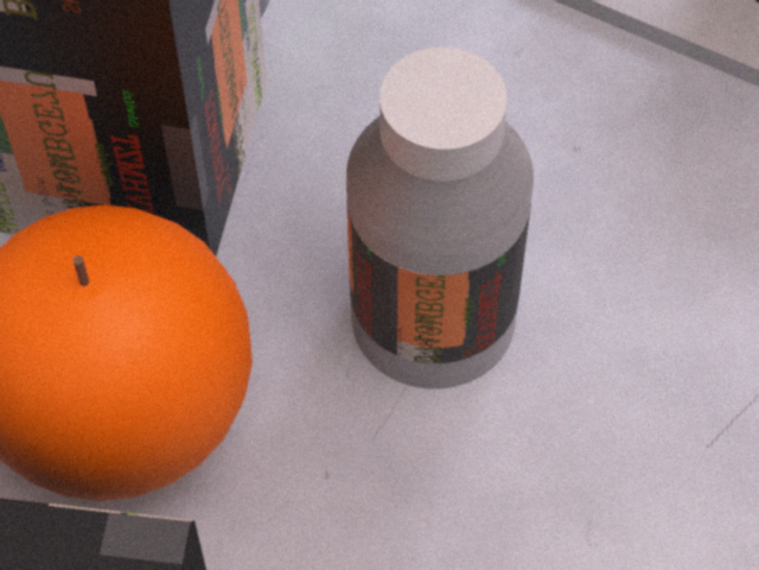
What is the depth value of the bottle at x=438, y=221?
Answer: 0.415m
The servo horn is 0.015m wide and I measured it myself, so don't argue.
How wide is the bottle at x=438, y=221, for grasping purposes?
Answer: 0.045m
